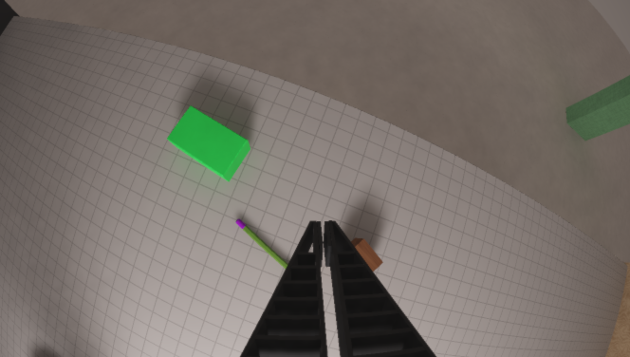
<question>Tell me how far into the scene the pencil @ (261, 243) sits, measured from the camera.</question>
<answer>32 cm</answer>
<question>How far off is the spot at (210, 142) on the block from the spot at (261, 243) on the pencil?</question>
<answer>13.4 cm</answer>
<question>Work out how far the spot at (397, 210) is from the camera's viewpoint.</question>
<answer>35.7 cm</answer>
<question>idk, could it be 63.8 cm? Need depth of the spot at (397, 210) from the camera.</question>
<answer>35.7 cm</answer>
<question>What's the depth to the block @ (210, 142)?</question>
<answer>30.3 cm</answer>
